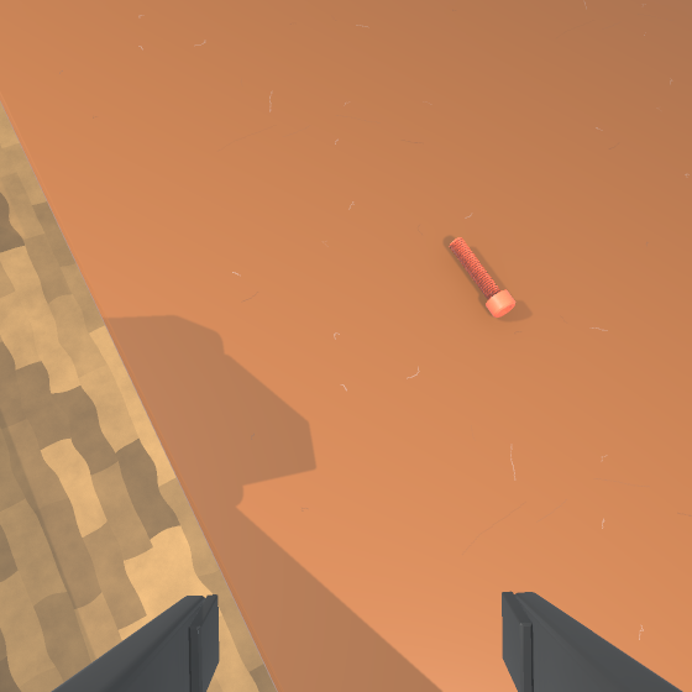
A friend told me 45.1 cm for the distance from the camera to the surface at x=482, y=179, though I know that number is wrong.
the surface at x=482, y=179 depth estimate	36.1 cm.
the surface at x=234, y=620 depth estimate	99 cm.
